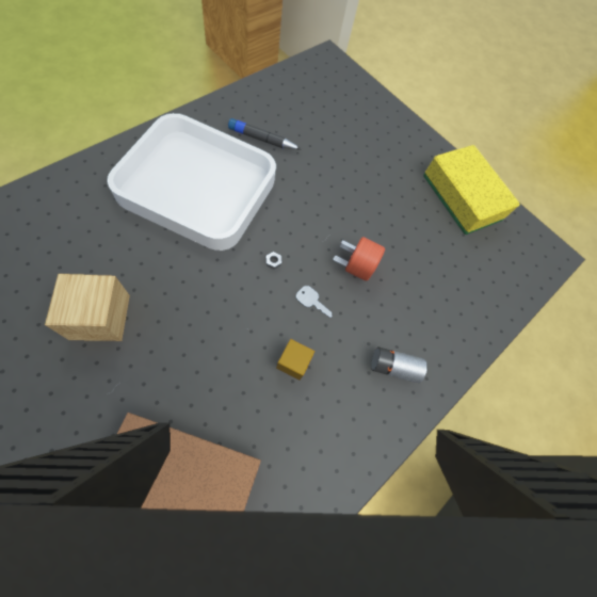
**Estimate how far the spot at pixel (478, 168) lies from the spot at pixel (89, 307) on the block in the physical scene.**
The direct distance between the spot at pixel (89, 307) on the block and the spot at pixel (478, 168) works out to 47.9 cm.

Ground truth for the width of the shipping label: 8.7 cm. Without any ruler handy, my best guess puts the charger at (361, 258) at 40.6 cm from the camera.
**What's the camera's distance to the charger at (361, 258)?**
The charger at (361, 258) has a depth from the camera of 39.3 cm.

